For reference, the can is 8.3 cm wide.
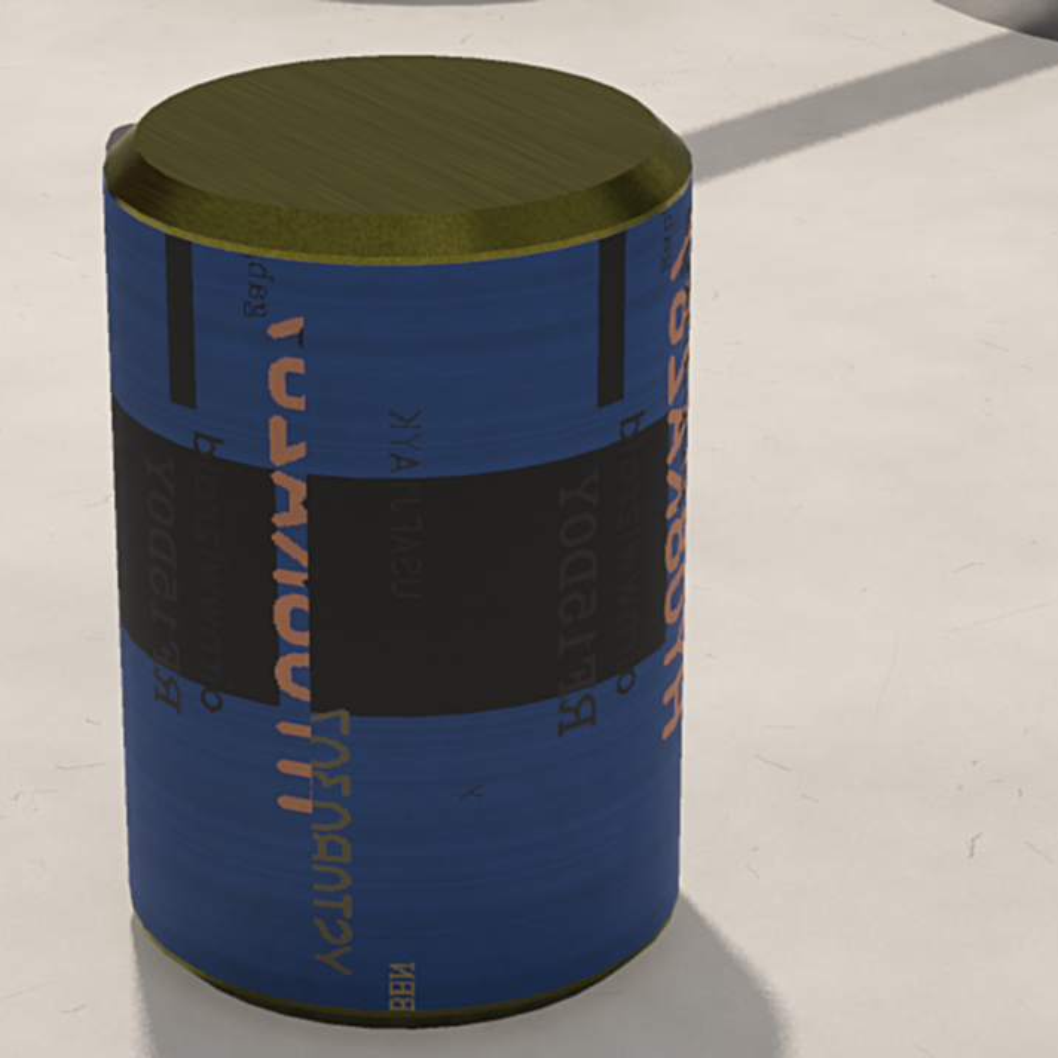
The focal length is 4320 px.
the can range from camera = 59.7 cm
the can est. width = 8.3 cm
